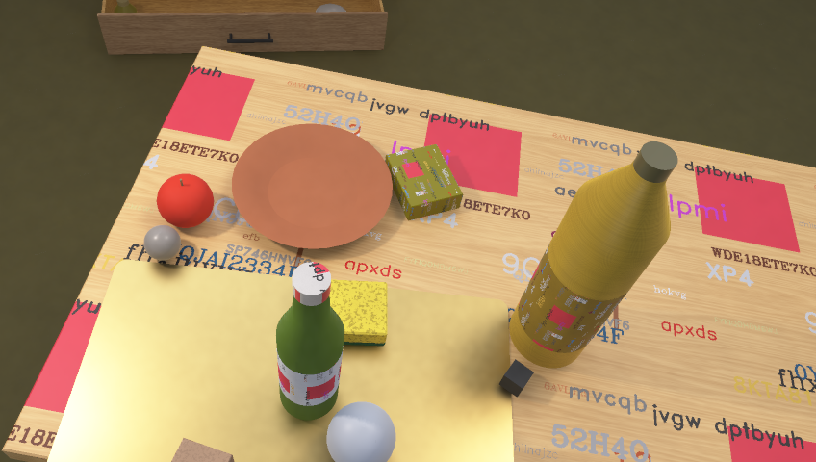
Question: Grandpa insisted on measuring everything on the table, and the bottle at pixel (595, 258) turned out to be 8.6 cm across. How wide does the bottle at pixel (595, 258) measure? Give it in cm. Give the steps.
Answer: Real size = 8.6 cm (given)
There's nothing to calculate: the width is 8.6 cm.
